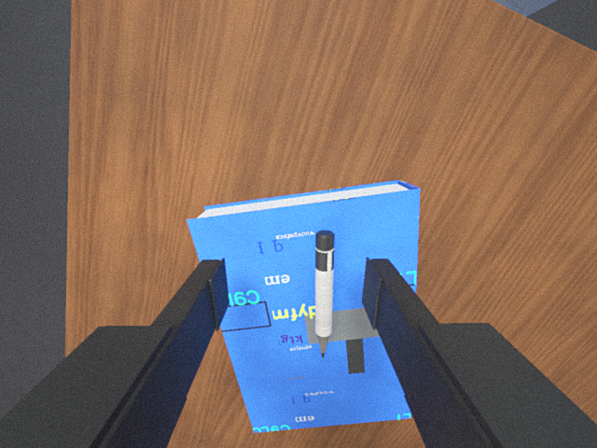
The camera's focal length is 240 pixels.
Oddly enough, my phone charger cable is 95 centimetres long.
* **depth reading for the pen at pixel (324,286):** 13 centimetres
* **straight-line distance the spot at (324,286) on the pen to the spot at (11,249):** 130 centimetres
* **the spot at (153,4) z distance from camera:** 12 centimetres
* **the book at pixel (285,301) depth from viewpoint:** 15 centimetres
